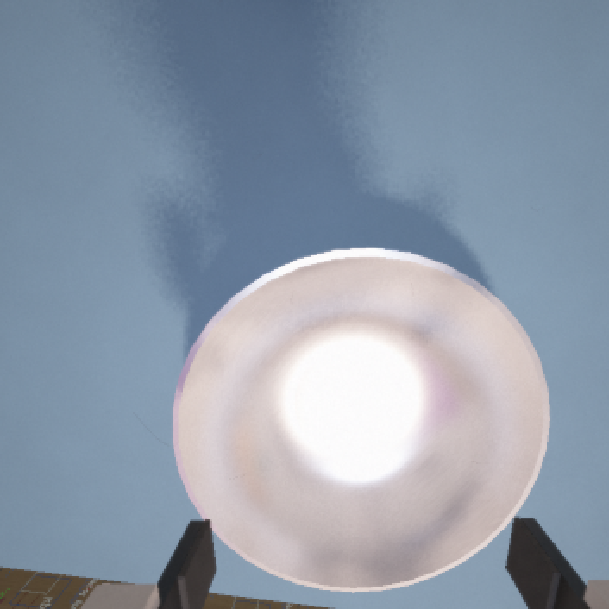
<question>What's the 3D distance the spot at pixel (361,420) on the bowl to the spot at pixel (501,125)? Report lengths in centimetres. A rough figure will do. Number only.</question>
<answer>18</answer>
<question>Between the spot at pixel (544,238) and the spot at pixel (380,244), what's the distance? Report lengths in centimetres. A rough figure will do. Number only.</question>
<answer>9</answer>
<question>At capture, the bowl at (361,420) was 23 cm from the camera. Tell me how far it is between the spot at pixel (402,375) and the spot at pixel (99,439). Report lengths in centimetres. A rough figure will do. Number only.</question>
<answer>20</answer>
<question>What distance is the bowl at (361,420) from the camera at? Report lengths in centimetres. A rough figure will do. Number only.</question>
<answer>23</answer>
